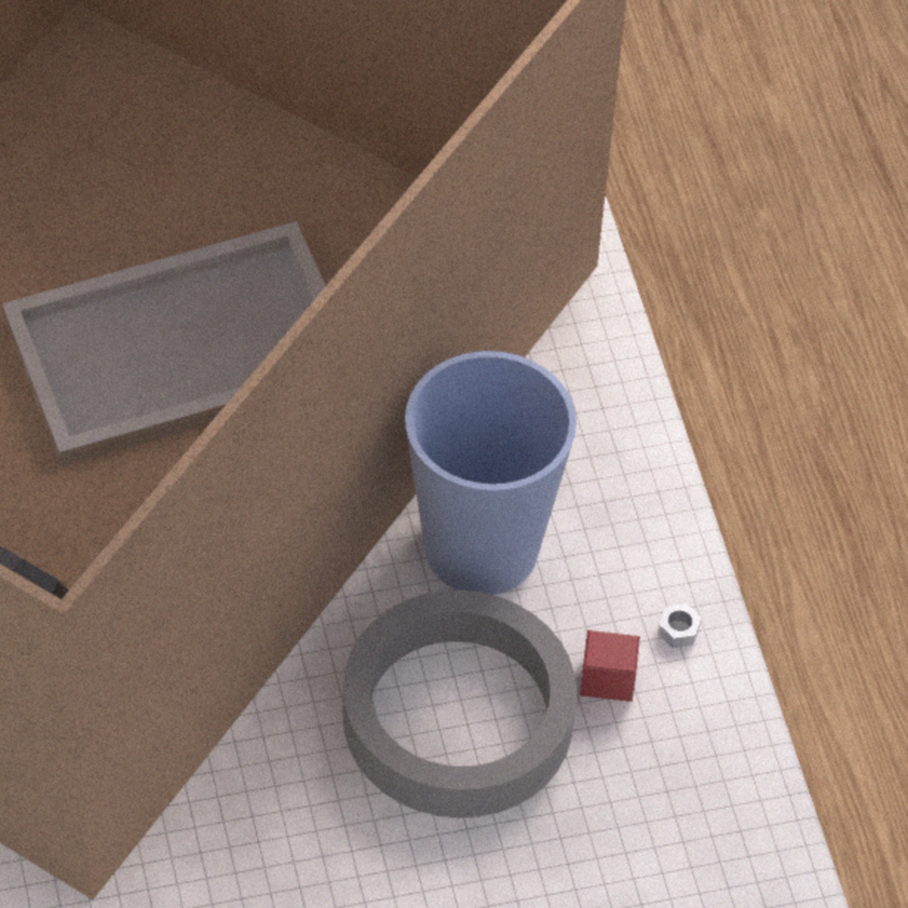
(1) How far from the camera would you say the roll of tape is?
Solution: Roughly 156 centimeters.
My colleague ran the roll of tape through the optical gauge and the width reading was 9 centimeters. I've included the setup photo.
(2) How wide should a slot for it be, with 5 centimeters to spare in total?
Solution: 14 centimeters.
